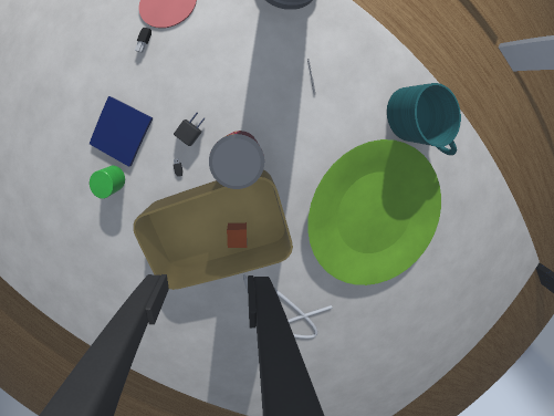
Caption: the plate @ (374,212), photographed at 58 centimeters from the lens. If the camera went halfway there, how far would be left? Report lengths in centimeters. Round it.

29

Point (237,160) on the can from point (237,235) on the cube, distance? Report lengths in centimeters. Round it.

22

